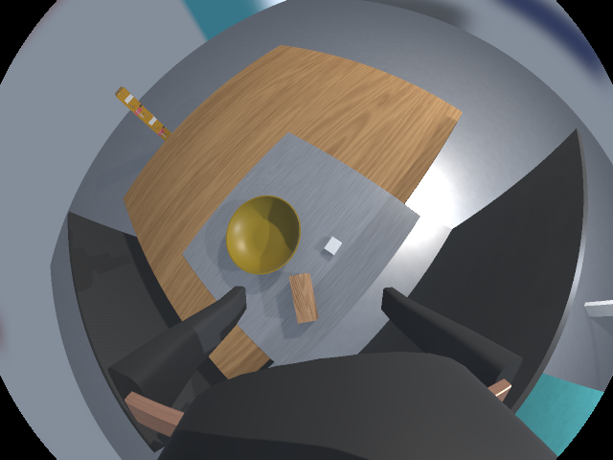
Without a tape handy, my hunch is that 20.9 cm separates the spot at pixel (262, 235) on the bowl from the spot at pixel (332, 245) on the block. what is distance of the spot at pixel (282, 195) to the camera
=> Approximately 50.8 cm
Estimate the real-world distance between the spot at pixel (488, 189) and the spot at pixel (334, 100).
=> Approximately 129.4 cm
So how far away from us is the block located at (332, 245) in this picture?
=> Approximately 43.8 cm
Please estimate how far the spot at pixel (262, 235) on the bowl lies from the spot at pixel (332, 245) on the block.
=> Approximately 16.5 cm
